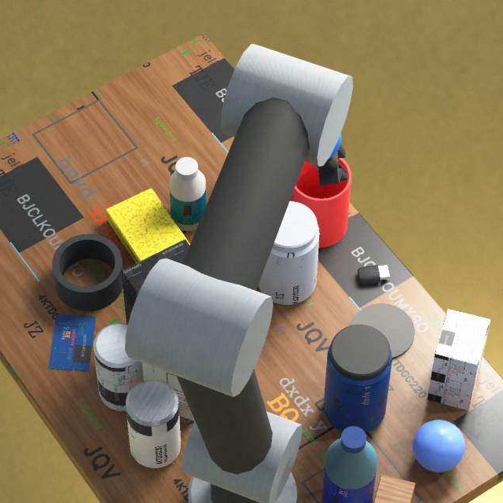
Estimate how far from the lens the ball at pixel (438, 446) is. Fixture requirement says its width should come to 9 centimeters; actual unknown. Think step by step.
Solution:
Actual size ≈ 6.5 cm
Endpoints: (413, 446), (464, 446)
Size in pixels = 464 - 413 = 51 px
Focal length ≈ 1930 px
Distance from the camera = focal length · actual size / size in pixels = 1930 · 6.5 / 51 = 246.0 cm
